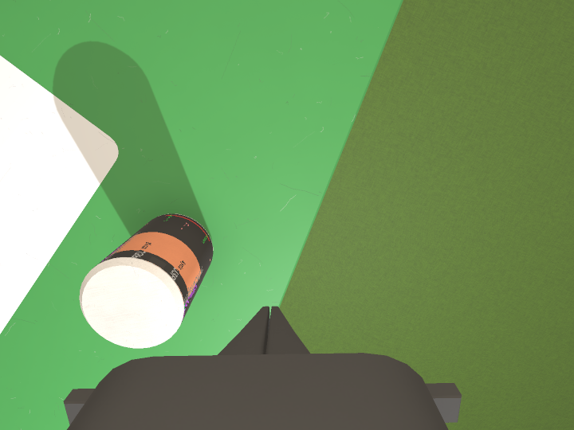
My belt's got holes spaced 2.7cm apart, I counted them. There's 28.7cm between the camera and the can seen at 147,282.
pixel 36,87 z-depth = 36.7cm
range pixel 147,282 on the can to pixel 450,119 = 149.4cm
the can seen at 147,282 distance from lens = 28.7cm
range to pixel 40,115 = 37.6cm
